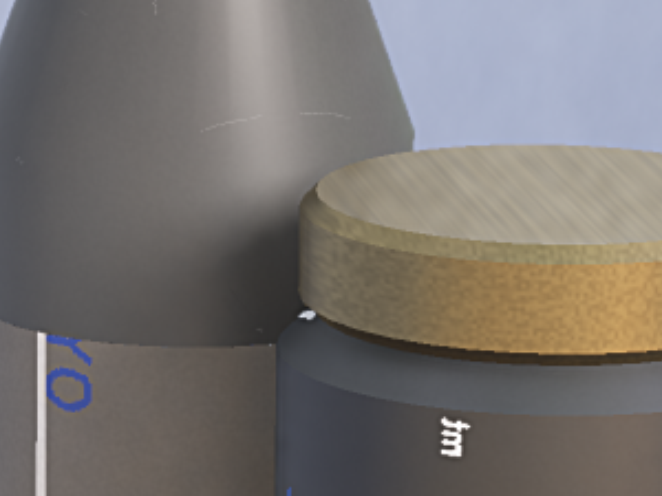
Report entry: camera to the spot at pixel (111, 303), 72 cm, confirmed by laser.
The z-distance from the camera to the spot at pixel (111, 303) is 72 cm.
